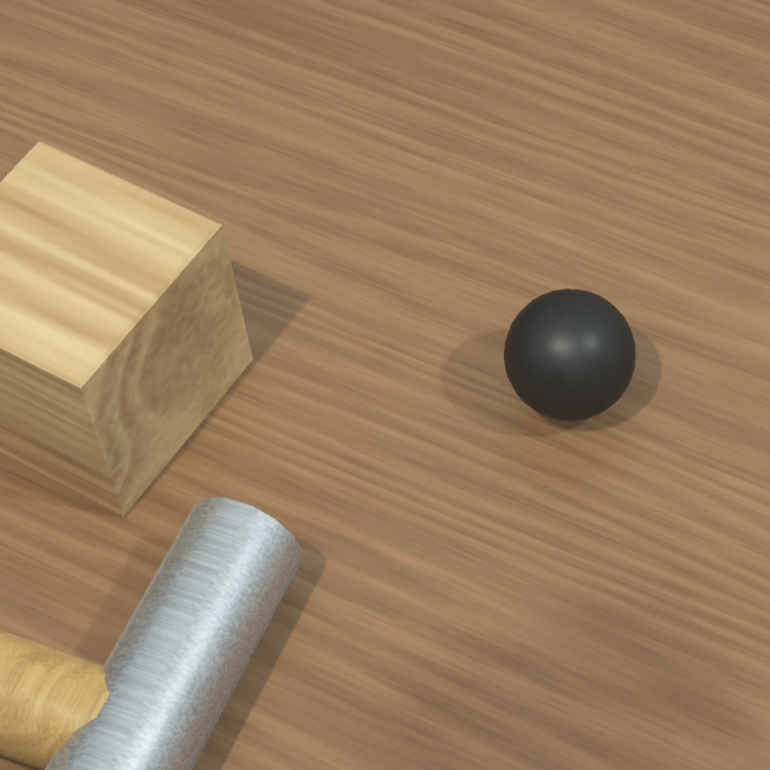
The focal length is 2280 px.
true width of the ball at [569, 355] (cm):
3
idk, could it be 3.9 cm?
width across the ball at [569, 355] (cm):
3
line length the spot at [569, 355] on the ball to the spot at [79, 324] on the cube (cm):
10.9
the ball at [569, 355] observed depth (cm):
51.7
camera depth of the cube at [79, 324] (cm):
49.6
